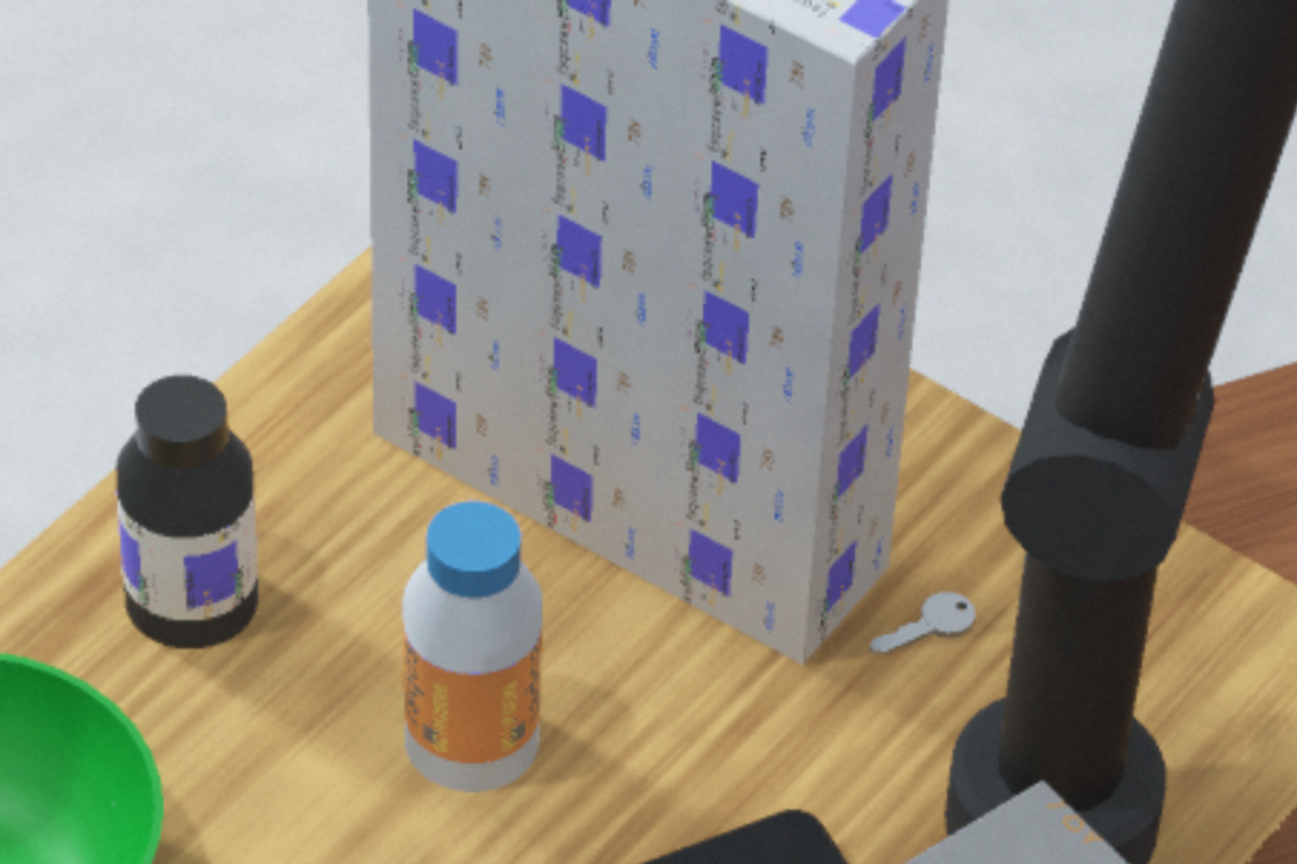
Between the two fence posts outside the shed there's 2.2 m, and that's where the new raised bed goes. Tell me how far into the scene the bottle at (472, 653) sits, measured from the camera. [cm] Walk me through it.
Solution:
Physical span ≈ 4.3 cm
Opposite edges: (406, 647), (540, 647)
Span in pixels = 540 - 406 = 134 px
Focal length ≈ 5090 px
Distance = focal length × physical span / span in pixels = 5090 × 4.3 / 134 = 163.3 cm
